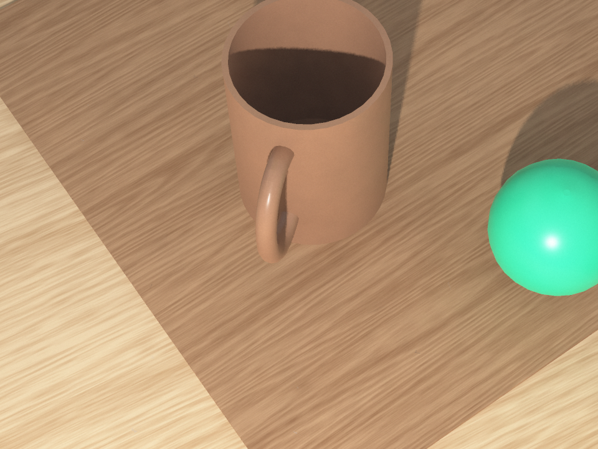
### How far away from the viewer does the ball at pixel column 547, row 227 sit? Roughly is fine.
0.6 m

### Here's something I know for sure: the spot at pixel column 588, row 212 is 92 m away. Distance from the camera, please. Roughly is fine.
About 0.6 m, going by the photo. Is 92 m a typo?

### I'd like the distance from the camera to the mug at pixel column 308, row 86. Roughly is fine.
0.68 m

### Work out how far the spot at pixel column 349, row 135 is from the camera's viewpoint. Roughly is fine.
0.59 m

